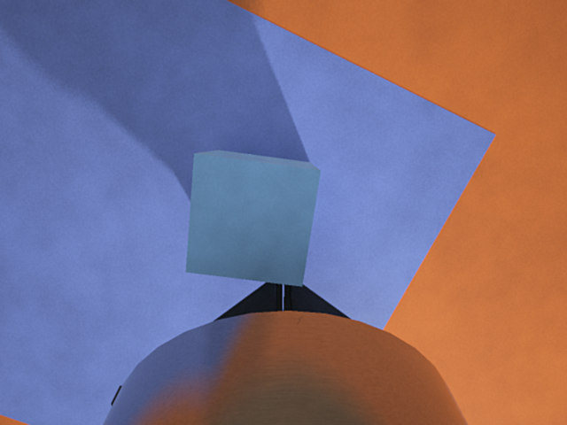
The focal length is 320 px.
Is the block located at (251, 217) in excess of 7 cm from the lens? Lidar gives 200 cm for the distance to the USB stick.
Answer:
Yes.
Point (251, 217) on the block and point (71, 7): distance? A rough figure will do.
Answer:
About 11 cm.
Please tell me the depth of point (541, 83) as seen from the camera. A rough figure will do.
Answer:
About 13 cm.
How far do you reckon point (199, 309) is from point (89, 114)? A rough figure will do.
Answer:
About 10 cm.
